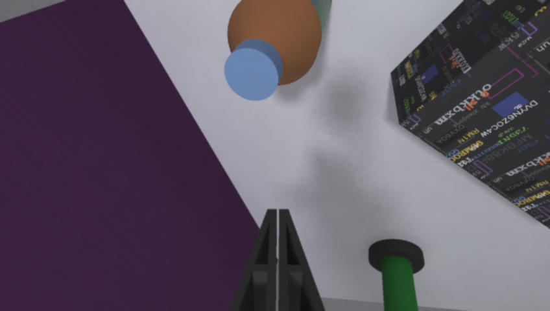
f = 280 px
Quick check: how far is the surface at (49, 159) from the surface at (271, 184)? 28.2 cm.
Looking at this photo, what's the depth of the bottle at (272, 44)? 15.4 cm.
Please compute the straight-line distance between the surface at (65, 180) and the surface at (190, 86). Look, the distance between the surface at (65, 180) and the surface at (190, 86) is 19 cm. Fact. 19 cm.
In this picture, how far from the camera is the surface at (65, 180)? 33.5 cm.
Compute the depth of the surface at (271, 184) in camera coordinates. 48.5 cm.
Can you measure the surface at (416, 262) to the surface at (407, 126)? 37 cm.
